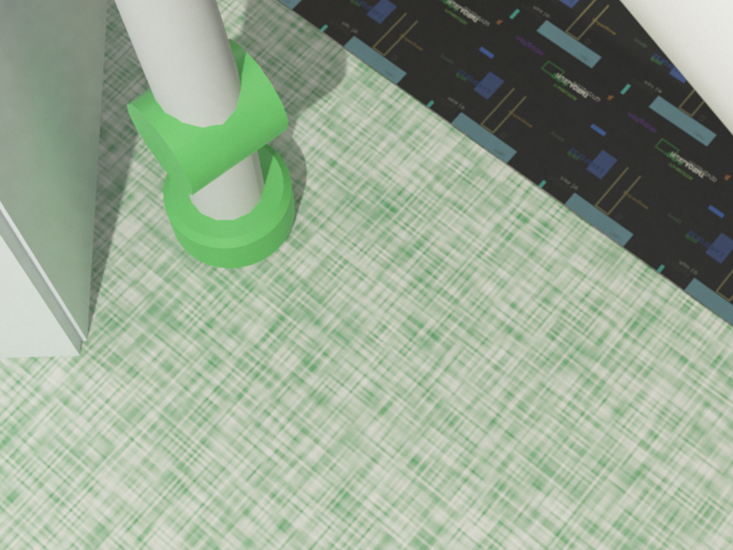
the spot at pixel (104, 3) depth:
790 millimetres
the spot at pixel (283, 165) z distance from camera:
717 millimetres
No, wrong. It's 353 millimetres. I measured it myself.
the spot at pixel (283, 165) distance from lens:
353 millimetres
